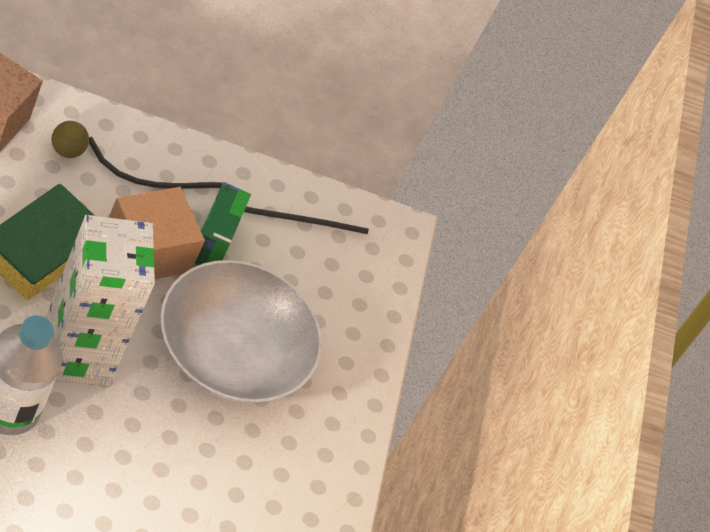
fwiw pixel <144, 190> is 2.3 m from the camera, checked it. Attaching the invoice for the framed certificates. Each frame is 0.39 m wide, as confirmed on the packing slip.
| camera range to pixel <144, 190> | 2.3 m. |
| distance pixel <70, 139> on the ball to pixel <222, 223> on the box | 0.17 m. |
